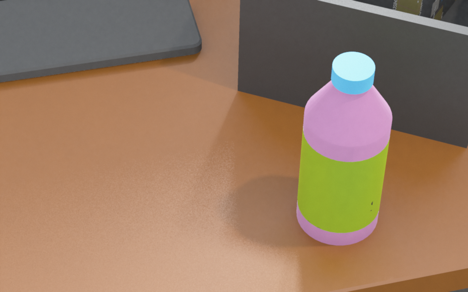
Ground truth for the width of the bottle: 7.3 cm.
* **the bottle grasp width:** 7.3 cm
